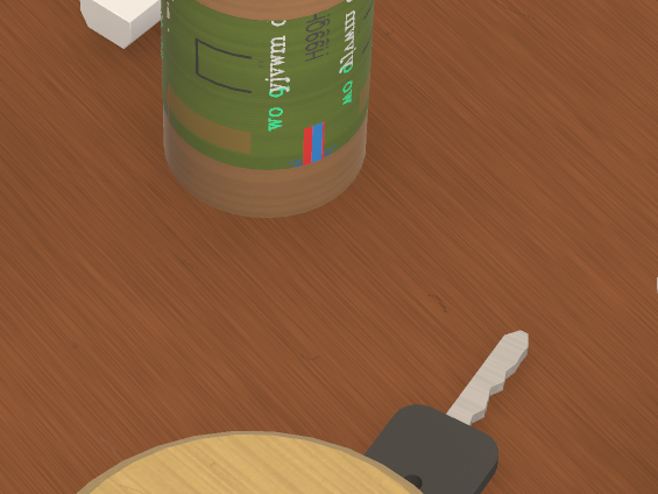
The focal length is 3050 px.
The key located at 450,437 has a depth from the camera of 60.7cm.
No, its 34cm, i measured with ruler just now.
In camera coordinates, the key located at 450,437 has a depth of 34cm.
